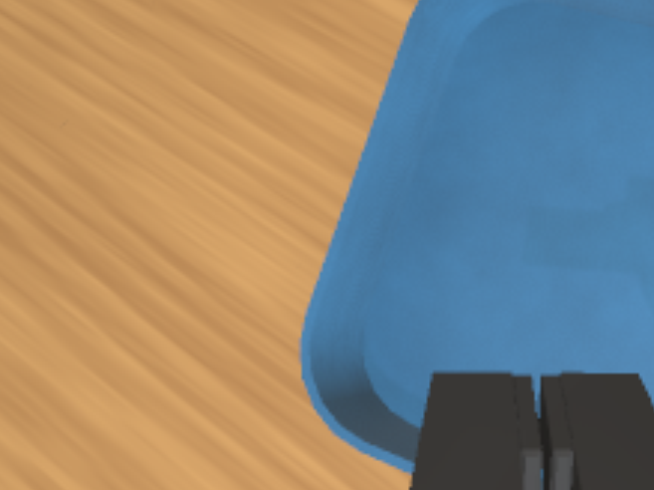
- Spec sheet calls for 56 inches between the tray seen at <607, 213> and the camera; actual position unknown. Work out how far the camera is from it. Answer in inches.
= 11.4
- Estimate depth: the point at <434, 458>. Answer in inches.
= 3.5
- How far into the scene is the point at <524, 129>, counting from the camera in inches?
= 12
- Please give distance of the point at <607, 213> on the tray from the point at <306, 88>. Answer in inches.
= 5.2
